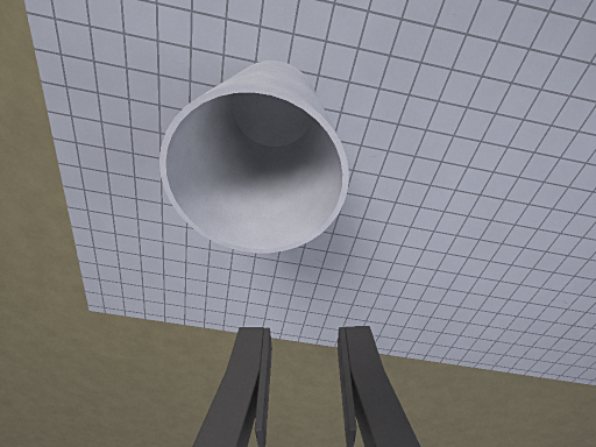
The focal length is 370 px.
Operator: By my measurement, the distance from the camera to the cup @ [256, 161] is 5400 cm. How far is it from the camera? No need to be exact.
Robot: I think there's been a mix-up: it looks like 26 cm, not 5400 cm.
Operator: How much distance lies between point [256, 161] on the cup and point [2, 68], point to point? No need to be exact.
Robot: roughly 102 cm
